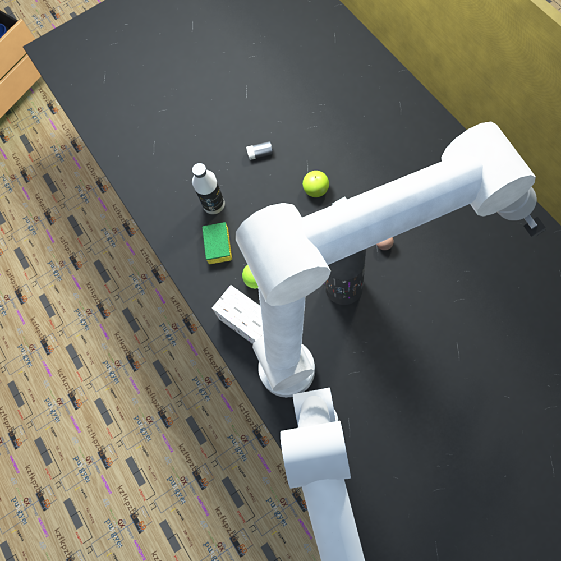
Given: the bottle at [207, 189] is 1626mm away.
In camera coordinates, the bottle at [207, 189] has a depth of 1626mm.
